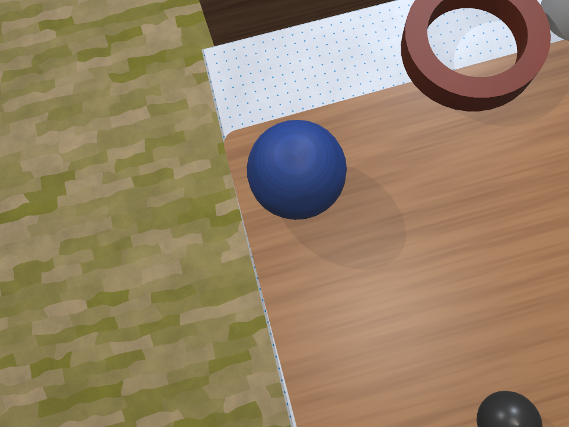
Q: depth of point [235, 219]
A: That's 133.8 cm.
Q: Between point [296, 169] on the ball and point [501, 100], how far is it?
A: Straight line: 18 cm.
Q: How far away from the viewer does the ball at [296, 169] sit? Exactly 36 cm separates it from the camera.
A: Depth: 36 cm.
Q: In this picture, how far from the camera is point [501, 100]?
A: 42.4 cm.
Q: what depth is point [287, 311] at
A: 40.6 cm from the camera.
